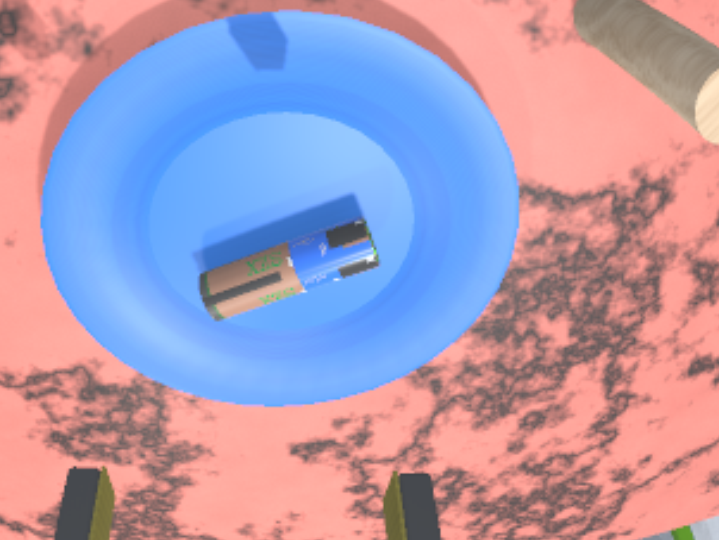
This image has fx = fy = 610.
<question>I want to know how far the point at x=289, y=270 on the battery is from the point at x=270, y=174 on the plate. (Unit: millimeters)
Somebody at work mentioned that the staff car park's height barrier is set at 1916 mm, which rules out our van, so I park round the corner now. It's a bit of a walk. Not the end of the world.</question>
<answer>Between the point at x=289, y=270 on the battery and the point at x=270, y=174 on the plate, the distance is 37 mm.</answer>
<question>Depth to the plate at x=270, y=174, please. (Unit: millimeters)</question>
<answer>The camera is separated from the plate at x=270, y=174 by 226 mm.</answer>
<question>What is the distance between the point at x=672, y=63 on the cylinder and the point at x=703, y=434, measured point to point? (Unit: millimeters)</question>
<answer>The point at x=672, y=63 on the cylinder and the point at x=703, y=434 are 348 mm apart.</answer>
